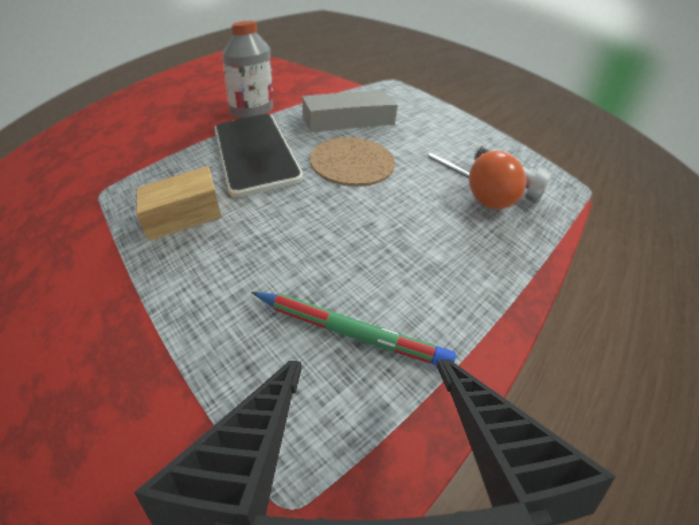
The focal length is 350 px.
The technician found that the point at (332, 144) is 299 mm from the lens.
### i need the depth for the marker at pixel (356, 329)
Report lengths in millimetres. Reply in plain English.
The depth of the marker at pixel (356, 329) is 177 mm.

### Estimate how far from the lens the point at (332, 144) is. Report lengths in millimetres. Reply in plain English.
Relative to the camera, the point at (332, 144) sits at a depth of 299 mm.

